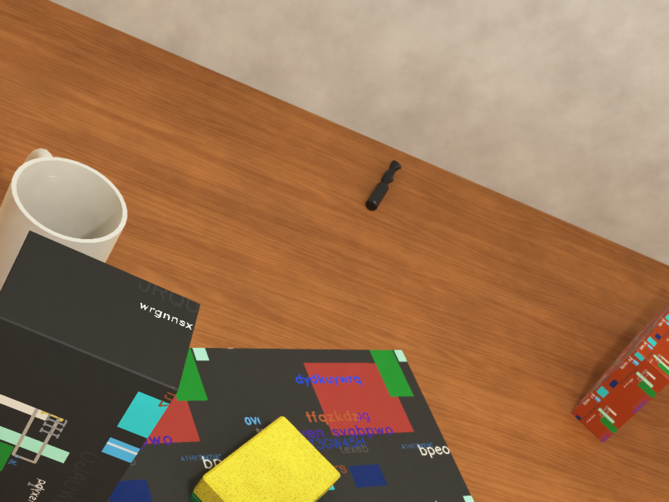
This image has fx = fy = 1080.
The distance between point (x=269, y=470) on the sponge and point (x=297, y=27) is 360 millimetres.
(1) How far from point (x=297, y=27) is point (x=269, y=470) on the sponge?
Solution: 360 millimetres.
